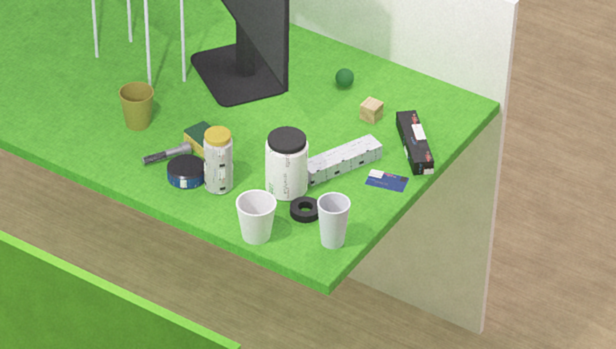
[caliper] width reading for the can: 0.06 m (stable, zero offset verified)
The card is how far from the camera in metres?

3.02 m.

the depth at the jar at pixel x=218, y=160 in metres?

The depth is 2.94 m.

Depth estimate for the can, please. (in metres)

It's 2.99 m away.

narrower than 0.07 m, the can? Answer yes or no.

yes

